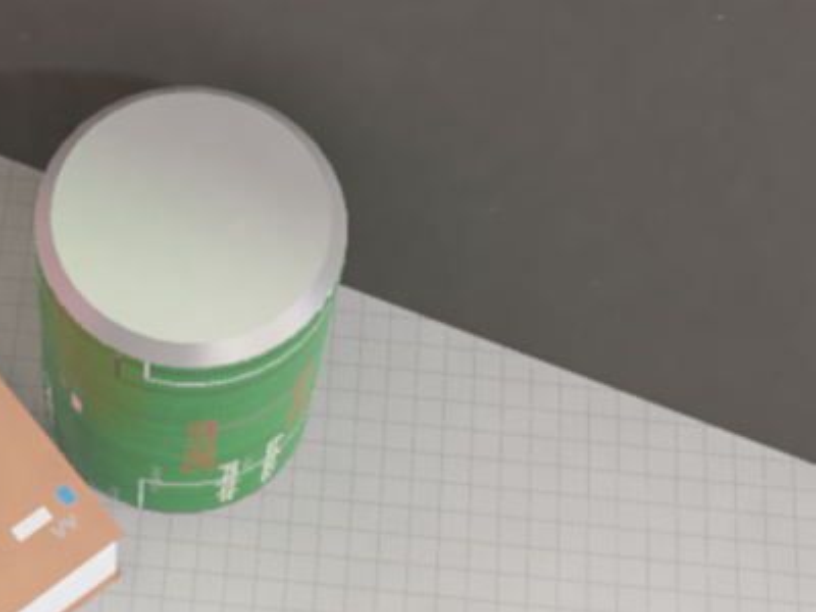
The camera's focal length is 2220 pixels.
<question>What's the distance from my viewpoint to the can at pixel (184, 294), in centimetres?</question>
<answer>51 centimetres.</answer>
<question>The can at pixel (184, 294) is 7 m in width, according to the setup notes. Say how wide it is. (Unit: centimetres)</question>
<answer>About 7 centimetres, going by the photo. Is 7 m a typo?</answer>
